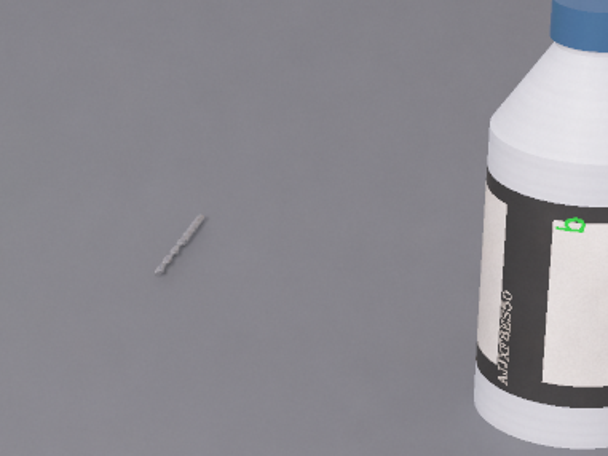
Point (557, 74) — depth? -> 78.8 centimeters
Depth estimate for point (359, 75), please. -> 114.6 centimeters
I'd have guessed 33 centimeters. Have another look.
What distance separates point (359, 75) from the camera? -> 114.6 centimeters
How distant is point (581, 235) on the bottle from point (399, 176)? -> 25.2 centimeters
